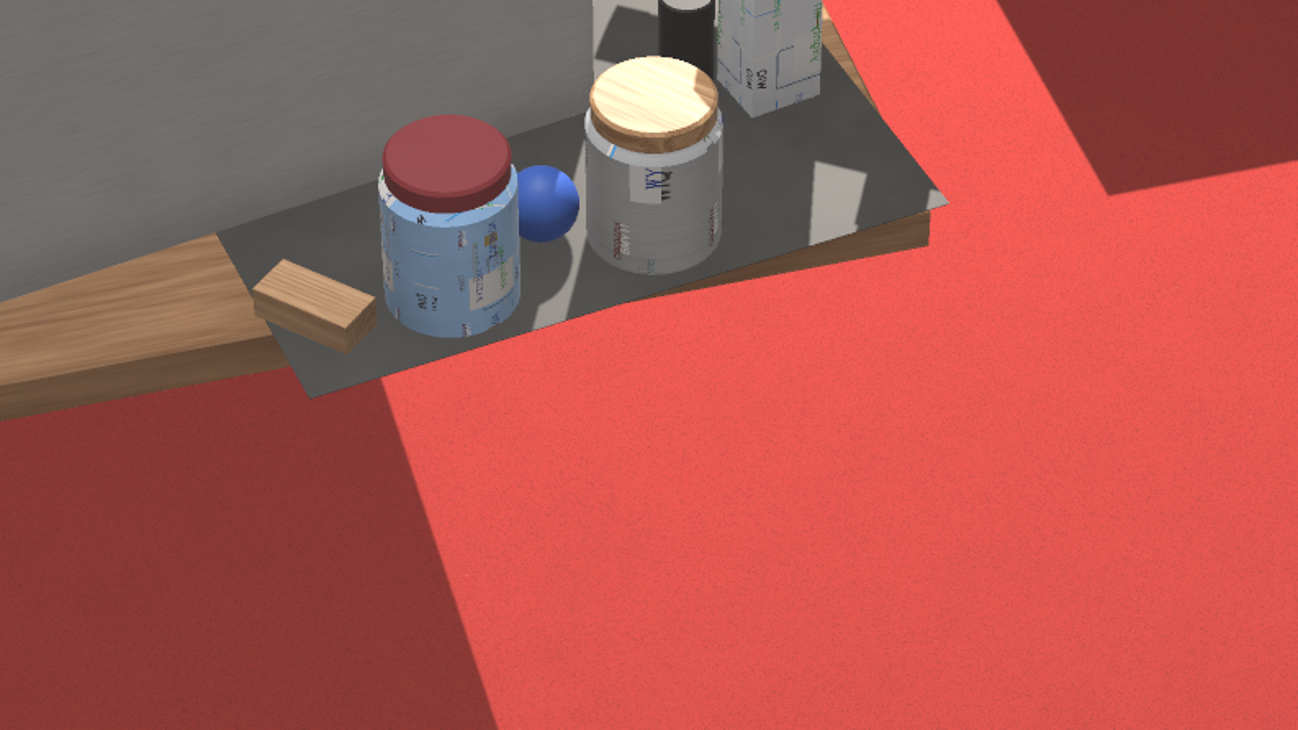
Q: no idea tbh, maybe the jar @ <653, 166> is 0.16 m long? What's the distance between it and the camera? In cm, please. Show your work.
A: Physical span ~ 11.9 cm
Edges: (653, 58), (653, 274)
Span in the image = 274 - 58 = 216 px
Focal length ~ 3920 px
Depth = focal length * physical span / span in the image = 3920 * 11.9 / 216 = 216.0 cm
